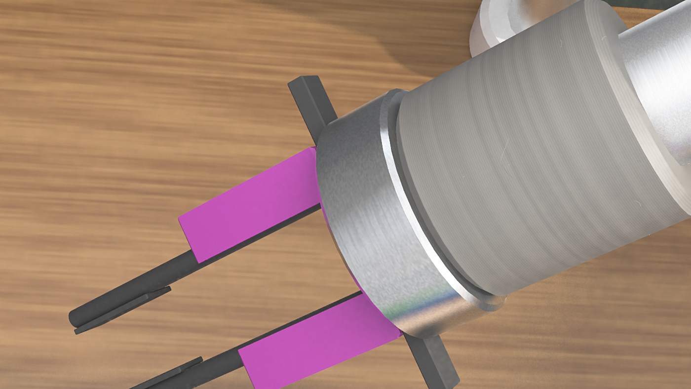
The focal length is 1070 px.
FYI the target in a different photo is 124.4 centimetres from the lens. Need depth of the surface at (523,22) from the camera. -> 55.7 centimetres
